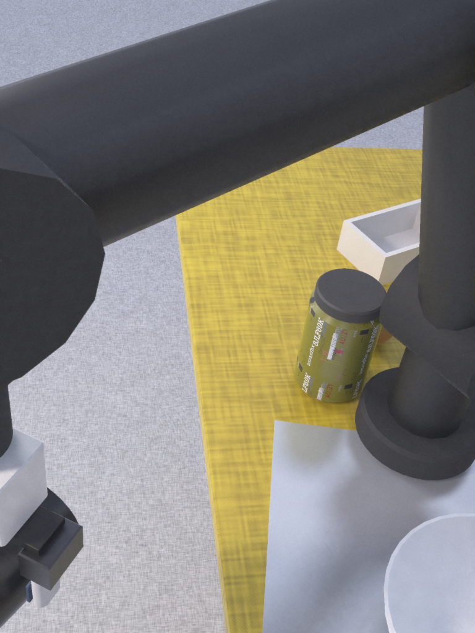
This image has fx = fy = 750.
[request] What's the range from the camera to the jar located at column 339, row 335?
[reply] 29.6 inches
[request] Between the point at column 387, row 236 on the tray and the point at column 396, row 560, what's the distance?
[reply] 21.9 inches
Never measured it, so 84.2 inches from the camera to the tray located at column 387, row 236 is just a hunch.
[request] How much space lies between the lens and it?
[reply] 42.1 inches
